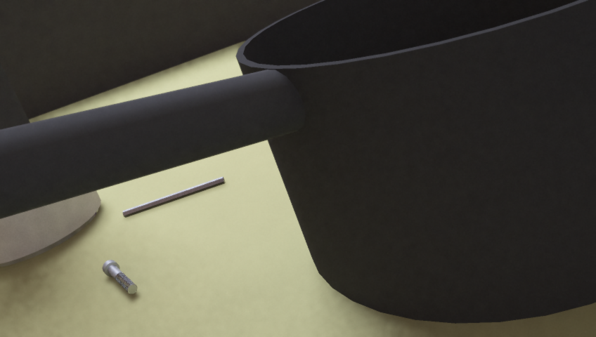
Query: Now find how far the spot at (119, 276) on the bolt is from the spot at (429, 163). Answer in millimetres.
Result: approx. 181 mm
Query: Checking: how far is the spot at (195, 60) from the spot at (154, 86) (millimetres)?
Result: approx. 108 mm
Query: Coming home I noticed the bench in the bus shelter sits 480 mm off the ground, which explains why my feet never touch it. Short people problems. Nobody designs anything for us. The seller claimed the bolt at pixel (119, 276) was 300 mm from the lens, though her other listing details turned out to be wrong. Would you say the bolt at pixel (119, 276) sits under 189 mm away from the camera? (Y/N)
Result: N
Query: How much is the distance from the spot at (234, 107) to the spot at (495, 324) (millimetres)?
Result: approx. 109 mm
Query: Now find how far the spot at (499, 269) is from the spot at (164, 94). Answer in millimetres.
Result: approx. 115 mm
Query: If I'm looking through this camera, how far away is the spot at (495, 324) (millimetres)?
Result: approx. 198 mm
